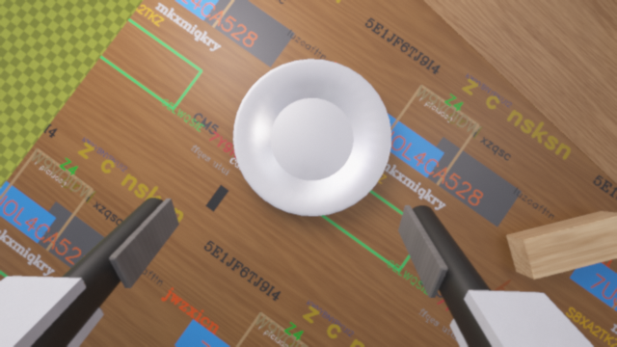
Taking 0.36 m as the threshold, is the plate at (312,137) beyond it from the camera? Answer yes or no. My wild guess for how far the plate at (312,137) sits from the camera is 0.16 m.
No.
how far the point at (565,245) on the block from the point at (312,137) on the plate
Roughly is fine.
0.26 m.
